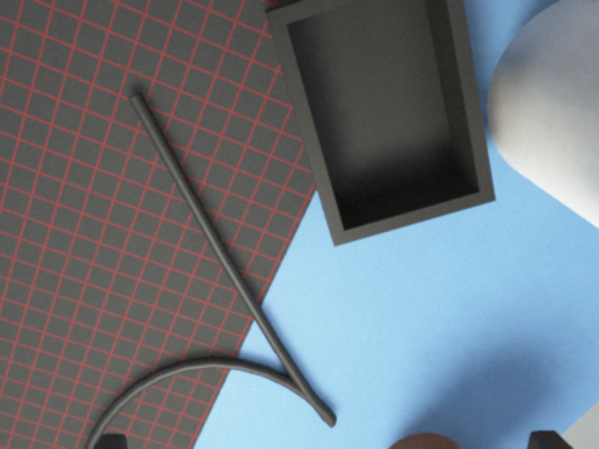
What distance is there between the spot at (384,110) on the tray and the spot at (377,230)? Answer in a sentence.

The 3D distance between the spot at (384,110) on the tray and the spot at (377,230) comes to 0.055 m.

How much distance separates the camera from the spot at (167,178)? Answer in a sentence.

Relative to the camera, the spot at (167,178) sits at a depth of 0.269 m.

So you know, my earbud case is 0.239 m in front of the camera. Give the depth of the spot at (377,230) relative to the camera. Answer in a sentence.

The z-distance from the camera to the spot at (377,230) is 0.251 m.

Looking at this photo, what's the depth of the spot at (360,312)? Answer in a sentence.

The z-distance from the camera to the spot at (360,312) is 0.306 m.

